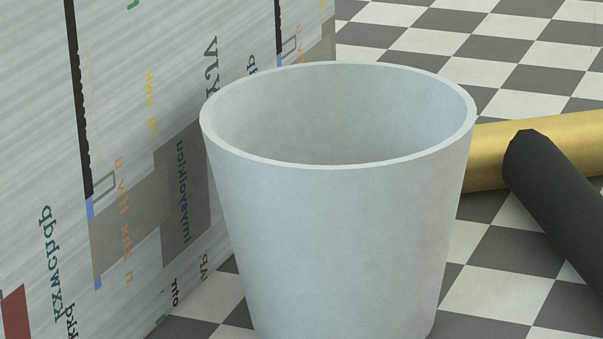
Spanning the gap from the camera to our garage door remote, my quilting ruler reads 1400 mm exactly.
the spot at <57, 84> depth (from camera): 428 mm
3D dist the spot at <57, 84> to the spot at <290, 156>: 113 mm
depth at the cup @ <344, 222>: 447 mm
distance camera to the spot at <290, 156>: 518 mm
